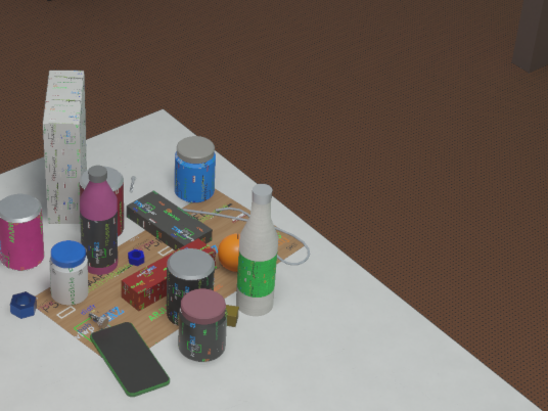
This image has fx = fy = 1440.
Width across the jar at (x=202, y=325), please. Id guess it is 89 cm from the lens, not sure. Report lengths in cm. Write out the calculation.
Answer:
Depth ≈ 217.9 cm
Edge pixels: (178, 325), (226, 325)
Size in the image = 226 − 178 = 48 px
True size = depth × size in the image ÷ focal length = 217.9 × 48 ÷ 1440 = 7.3 cm
